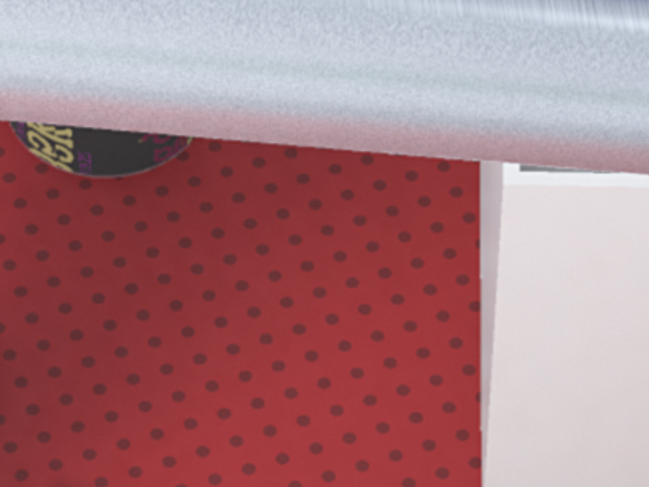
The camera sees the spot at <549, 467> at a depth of 1511 mm.
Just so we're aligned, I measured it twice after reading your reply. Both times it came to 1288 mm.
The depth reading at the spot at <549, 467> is 1288 mm.
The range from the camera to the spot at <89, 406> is 1331 mm.
